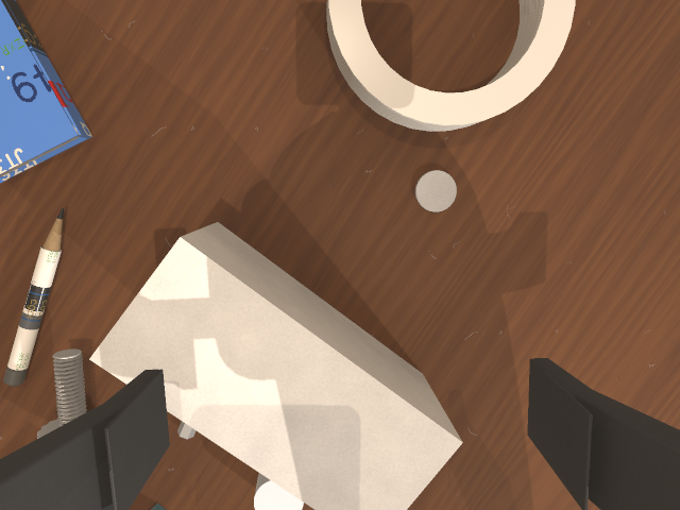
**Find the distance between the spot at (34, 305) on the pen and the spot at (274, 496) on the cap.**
roughly 5.6in

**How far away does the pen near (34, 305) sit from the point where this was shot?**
roughly 8.7in

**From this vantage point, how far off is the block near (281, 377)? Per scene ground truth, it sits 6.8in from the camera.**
6.8in

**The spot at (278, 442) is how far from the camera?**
roughly 6.9in

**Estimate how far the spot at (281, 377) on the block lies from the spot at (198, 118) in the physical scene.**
roughly 4.9in

